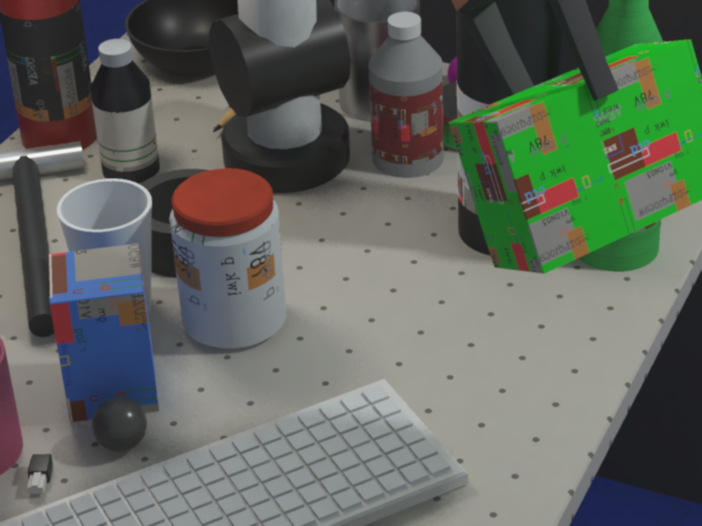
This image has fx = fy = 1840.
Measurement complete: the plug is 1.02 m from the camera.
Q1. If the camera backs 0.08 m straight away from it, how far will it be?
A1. 1.1 m

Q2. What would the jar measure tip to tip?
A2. approximately 0.11 m

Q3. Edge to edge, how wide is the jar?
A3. approximately 0.06 m

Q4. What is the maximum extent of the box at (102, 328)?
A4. approximately 0.09 m

